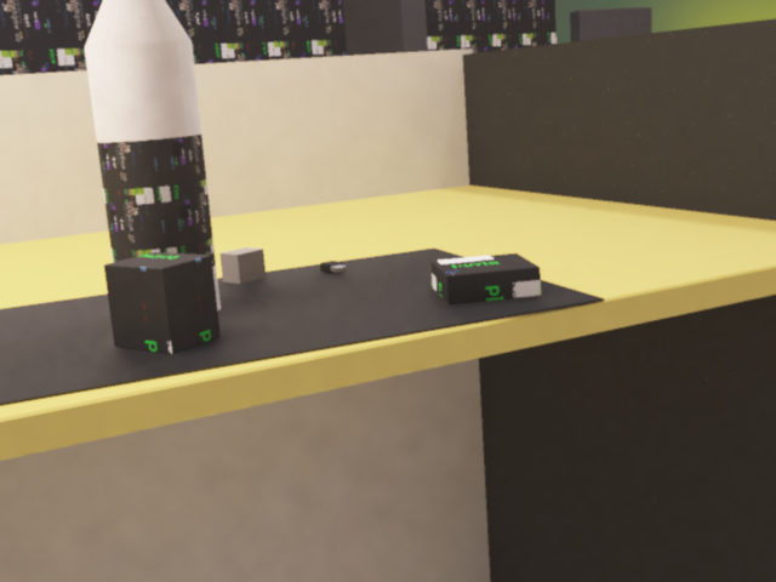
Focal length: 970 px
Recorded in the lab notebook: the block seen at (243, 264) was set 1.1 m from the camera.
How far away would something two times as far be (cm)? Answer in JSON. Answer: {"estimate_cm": 220}
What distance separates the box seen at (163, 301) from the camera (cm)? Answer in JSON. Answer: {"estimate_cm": 80.8}
